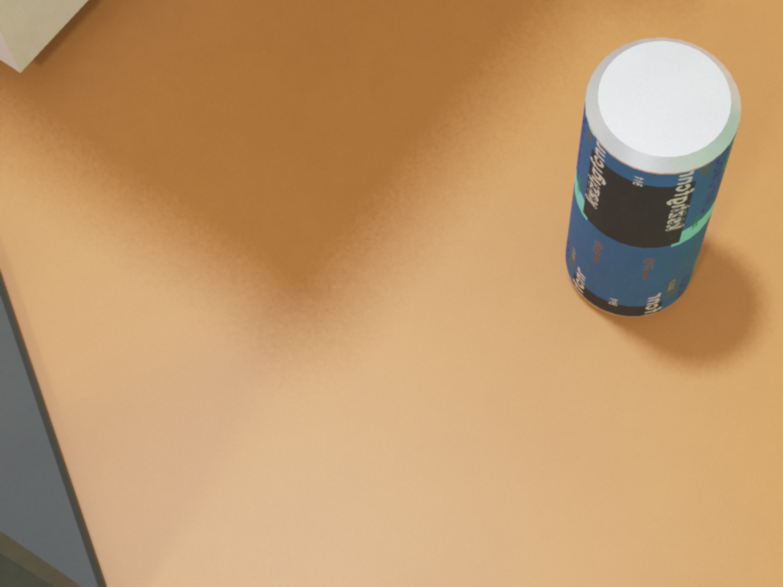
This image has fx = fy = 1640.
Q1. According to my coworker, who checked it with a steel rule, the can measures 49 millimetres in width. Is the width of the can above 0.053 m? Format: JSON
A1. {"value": false}

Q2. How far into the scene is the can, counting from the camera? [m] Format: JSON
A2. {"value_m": 0.529}

